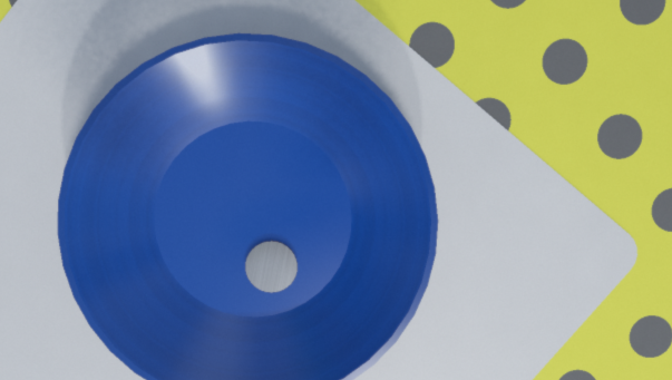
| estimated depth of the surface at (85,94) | 252 mm |
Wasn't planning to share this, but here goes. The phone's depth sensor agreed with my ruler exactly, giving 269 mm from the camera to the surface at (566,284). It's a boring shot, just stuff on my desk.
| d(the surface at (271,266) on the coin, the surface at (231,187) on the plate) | 41 mm |
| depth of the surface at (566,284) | 269 mm |
